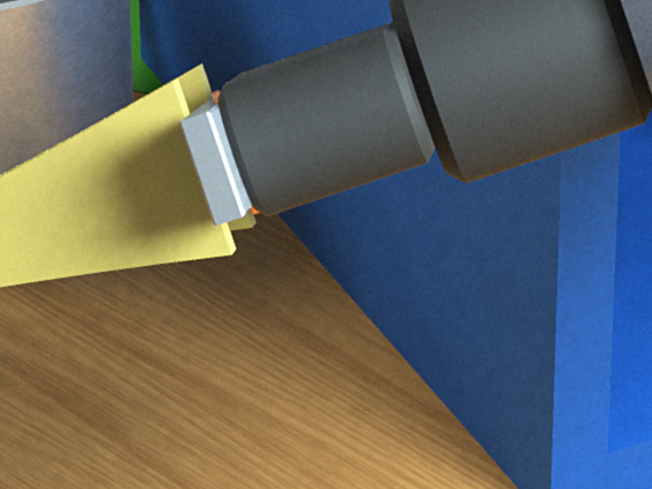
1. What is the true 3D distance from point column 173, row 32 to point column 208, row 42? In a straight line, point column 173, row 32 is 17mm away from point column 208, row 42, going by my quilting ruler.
17mm
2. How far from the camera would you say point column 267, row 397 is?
794mm
